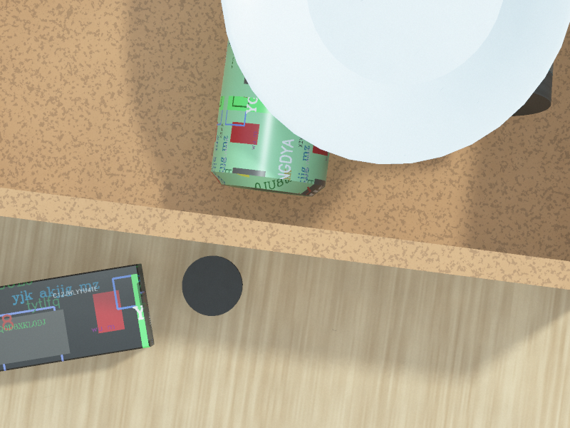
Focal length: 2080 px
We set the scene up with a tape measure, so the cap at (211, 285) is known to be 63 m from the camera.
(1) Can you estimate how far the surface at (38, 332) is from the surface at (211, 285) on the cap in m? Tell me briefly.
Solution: Straight line: 0.1 m.
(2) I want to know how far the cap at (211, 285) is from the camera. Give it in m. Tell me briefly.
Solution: About 1.12 m, going by the photo. Is 63 m a typo?
